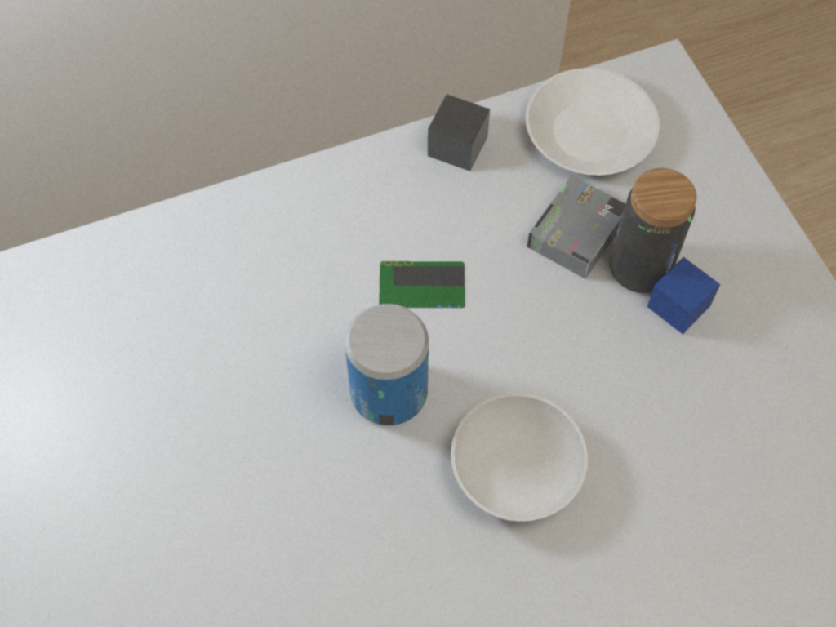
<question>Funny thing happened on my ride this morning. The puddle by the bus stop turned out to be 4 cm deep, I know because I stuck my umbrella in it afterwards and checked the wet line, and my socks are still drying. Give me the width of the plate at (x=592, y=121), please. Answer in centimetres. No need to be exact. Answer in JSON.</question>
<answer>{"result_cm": 14}</answer>
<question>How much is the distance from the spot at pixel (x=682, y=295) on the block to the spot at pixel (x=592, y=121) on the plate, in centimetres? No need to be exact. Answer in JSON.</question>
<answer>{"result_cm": 25}</answer>
